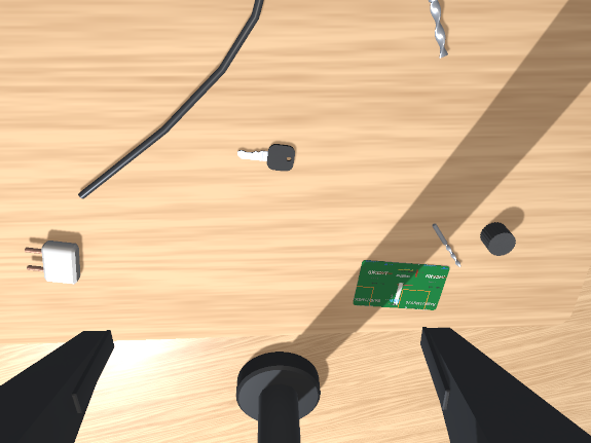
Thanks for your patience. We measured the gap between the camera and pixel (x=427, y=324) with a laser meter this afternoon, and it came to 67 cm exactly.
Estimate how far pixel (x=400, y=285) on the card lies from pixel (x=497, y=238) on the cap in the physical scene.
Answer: A straight line from pixel (x=497, y=238) on the cap to pixel (x=400, y=285) on the card would be 14 cm long.
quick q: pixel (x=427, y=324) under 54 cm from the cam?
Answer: Nope
